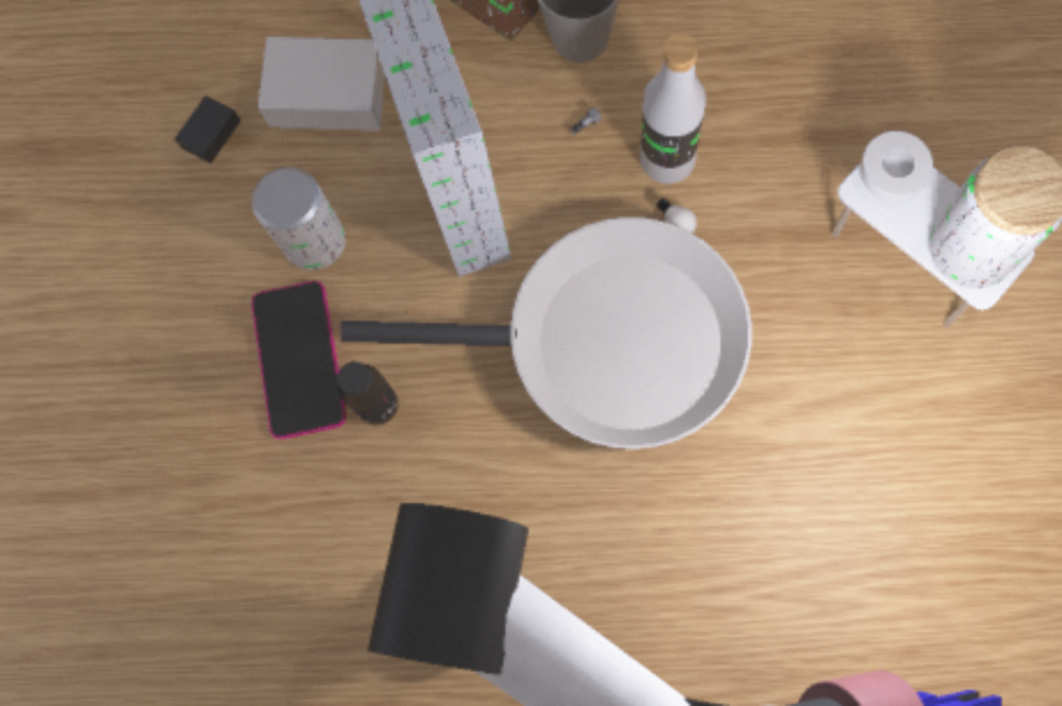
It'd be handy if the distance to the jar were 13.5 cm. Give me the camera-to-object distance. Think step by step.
True size ≈ 8.3 cm
Edge pixels: (965, 182), (1034, 251)
Size in the image = √((1034 - 965)² + (251 - 182)²) = 98 px
Focal length ≈ 1160 px
Depth = focal length · true size / size in the image = 1160 · 8.3 / 98 = 98.2 cm
